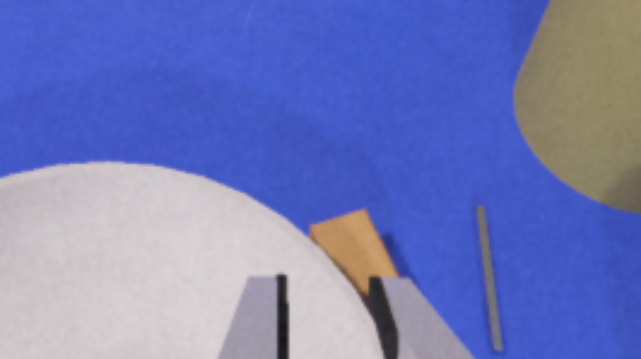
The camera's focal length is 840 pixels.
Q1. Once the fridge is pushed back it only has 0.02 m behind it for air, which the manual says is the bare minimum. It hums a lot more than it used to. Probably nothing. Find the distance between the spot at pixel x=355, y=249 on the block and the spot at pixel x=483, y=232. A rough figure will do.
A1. About 0.05 m.

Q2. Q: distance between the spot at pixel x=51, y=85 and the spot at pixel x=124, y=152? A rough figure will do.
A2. About 0.04 m.

